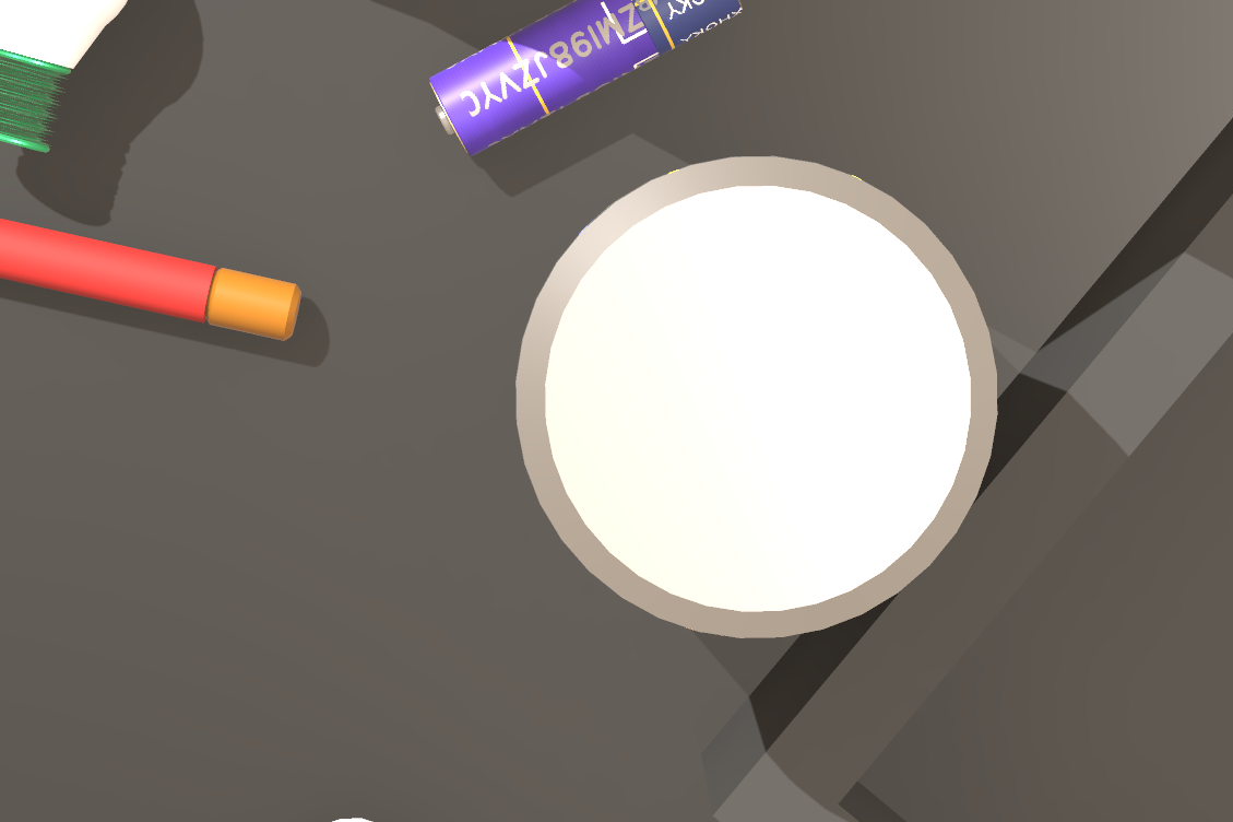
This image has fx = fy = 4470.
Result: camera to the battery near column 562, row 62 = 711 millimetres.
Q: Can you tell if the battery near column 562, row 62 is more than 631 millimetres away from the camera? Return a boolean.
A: true
